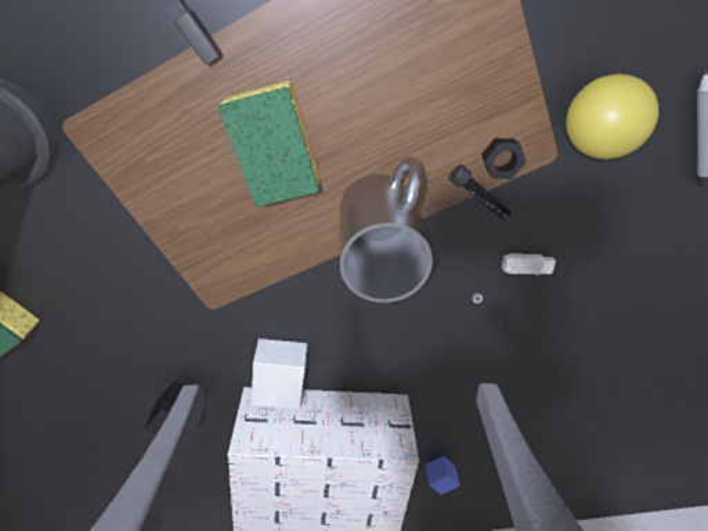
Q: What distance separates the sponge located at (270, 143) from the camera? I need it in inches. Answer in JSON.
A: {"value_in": 14.9}
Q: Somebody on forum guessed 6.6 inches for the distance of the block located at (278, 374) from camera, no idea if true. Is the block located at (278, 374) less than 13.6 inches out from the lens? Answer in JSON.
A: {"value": false}
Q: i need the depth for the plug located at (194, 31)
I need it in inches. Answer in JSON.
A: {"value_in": 13.7}
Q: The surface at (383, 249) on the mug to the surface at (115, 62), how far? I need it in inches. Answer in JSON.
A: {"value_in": 11}
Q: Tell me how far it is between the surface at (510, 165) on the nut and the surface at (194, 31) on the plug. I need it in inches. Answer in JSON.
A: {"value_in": 11.3}
